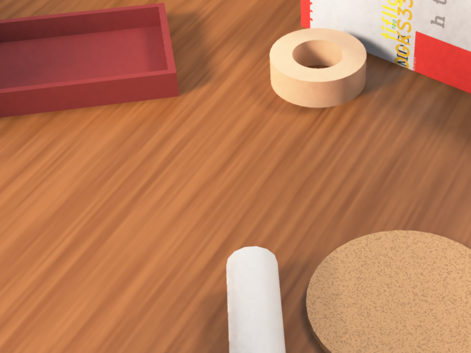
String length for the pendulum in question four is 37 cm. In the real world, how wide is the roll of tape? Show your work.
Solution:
Distance from the camera ~ 59.7 cm
Edges: (270, 68), (365, 68)
Apparent span = 365 - 270 = 95 px
Focal length ~ 990 px
Physical span = distance from the camera * apparent span / focal length = 59.7 * 95 / 990 = 5.7 cm
